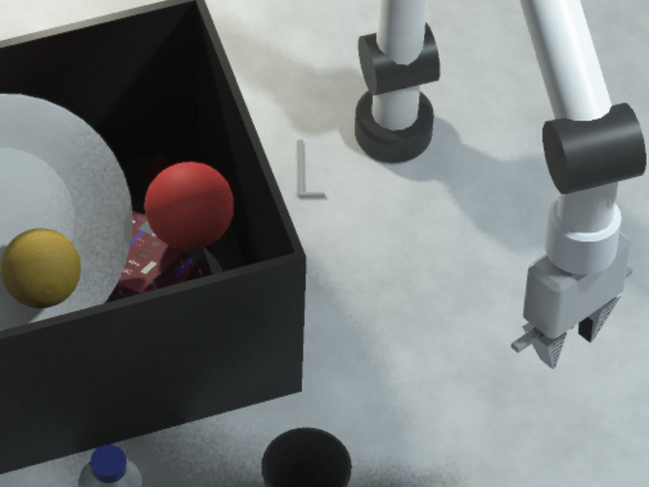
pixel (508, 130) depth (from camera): 2.78 meters
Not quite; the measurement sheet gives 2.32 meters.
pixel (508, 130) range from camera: 2.32 meters
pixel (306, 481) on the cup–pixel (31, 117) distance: 0.34 meters
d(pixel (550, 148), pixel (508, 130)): 0.51 meters
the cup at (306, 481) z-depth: 2.13 meters
